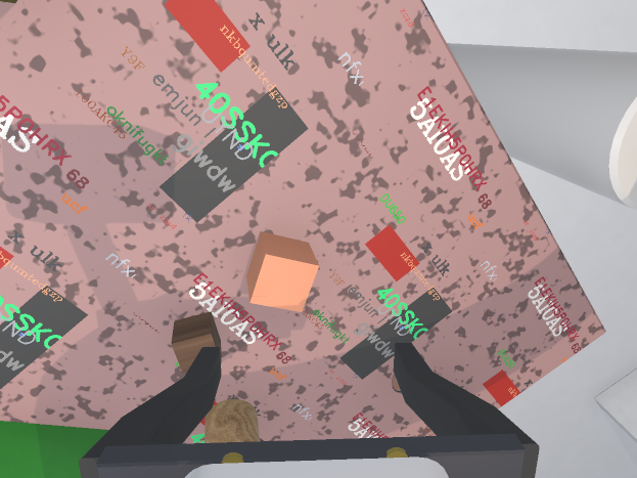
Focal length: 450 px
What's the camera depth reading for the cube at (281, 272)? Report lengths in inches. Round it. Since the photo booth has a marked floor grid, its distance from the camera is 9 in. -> 9 in
